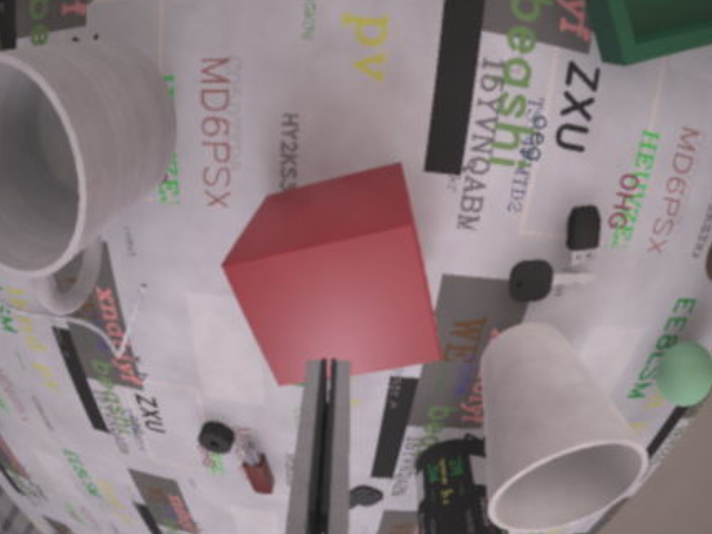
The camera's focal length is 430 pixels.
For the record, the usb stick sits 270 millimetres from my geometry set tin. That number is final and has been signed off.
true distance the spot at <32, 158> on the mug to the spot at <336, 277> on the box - 177 millimetres
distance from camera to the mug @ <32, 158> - 177 millimetres
